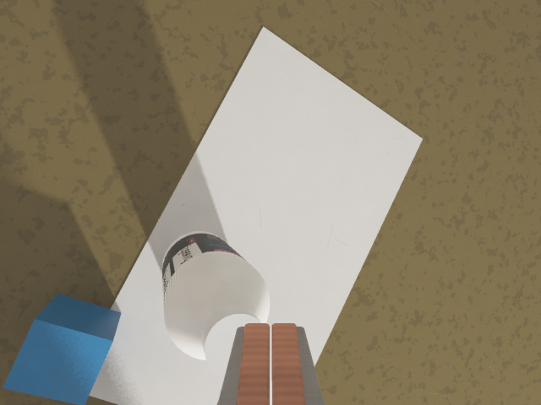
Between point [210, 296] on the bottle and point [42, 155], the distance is 7.9 in.
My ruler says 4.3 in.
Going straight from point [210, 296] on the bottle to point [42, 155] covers 4.3 in.
